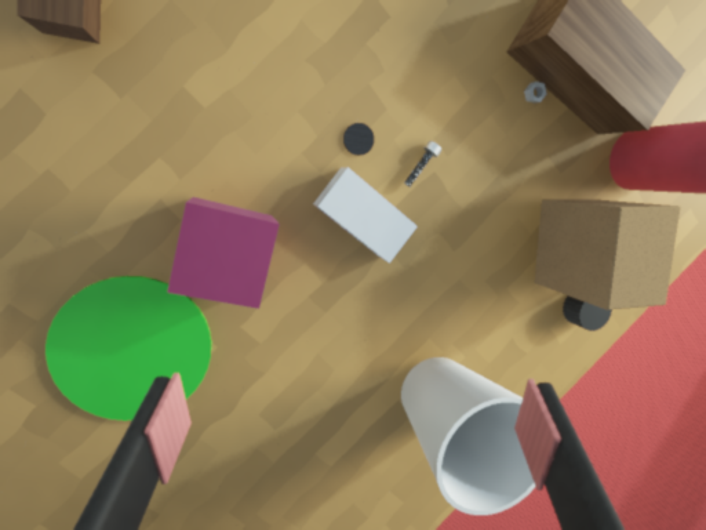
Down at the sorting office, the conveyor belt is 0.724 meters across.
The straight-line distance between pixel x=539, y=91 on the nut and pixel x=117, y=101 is 0.288 meters.
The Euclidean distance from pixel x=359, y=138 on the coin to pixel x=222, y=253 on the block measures 0.124 meters.
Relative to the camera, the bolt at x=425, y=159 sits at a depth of 0.32 meters.
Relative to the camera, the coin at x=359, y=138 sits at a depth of 0.311 meters.
